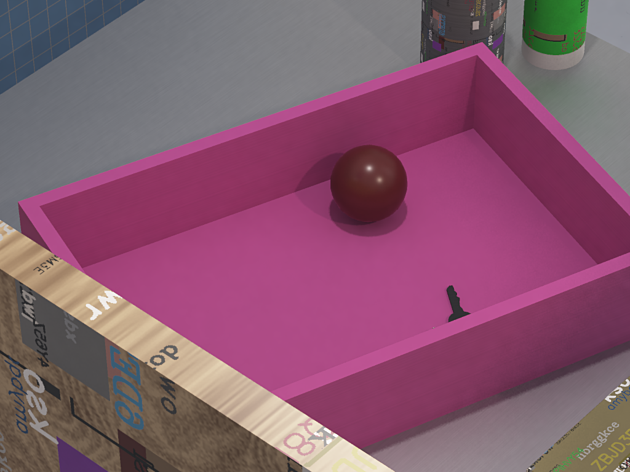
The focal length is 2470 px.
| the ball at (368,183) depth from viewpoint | 1.781 m |
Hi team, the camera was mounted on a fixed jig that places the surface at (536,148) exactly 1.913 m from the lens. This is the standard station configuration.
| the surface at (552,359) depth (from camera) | 1.795 m |
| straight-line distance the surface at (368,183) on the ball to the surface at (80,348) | 0.869 m |
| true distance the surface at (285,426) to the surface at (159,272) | 0.918 m |
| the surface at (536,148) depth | 1.913 m |
